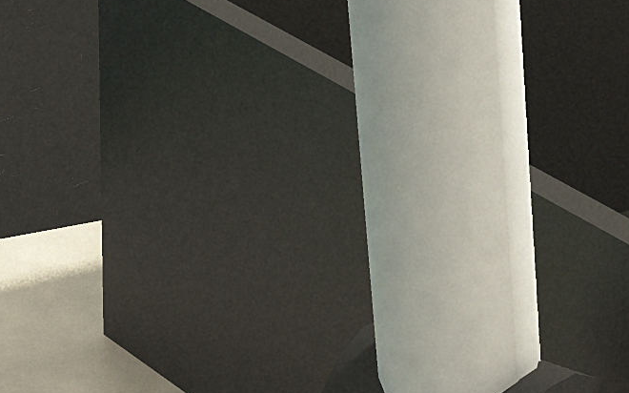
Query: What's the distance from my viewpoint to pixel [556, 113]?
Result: 1.67 m
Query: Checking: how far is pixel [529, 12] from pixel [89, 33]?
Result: 2.34 m
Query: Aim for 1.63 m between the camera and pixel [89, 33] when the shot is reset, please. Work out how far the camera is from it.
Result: 3.95 m
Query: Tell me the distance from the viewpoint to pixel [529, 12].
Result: 1.64 m
